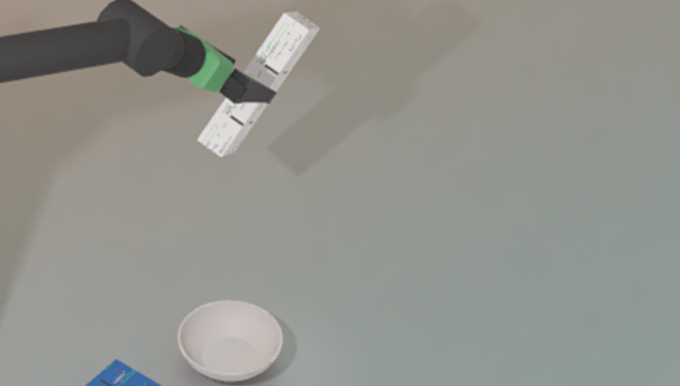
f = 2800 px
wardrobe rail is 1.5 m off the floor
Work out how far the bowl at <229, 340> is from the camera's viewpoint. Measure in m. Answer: 3.33
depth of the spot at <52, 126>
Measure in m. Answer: 3.6
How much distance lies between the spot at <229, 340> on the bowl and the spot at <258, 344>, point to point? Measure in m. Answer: 0.04
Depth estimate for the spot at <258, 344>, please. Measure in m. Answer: 3.32
